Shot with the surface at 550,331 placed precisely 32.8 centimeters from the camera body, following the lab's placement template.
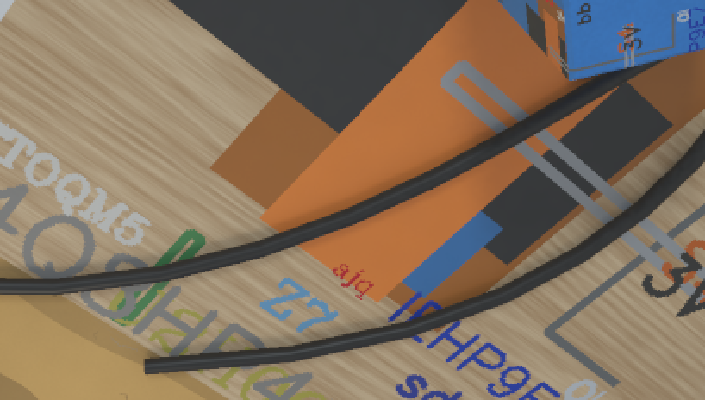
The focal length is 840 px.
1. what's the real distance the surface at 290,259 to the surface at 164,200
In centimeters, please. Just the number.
5
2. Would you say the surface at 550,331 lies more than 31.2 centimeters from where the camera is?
yes
